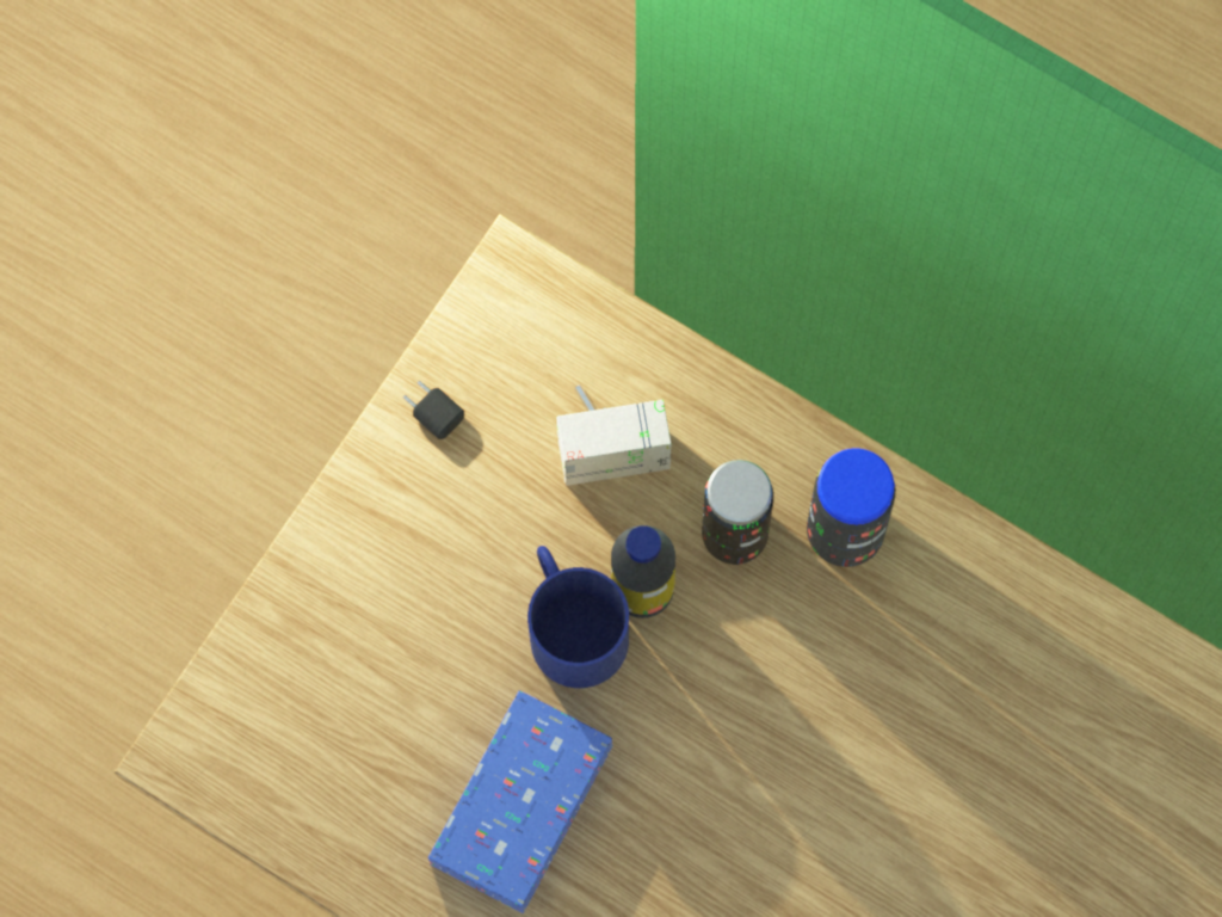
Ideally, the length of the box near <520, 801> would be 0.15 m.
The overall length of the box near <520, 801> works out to 0.17 m.
